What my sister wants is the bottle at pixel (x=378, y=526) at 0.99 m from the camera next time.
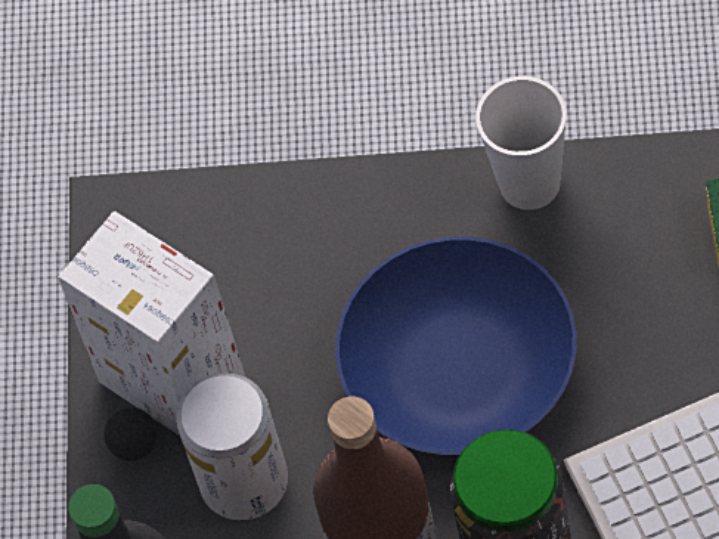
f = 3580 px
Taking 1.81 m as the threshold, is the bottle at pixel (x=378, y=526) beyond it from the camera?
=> yes
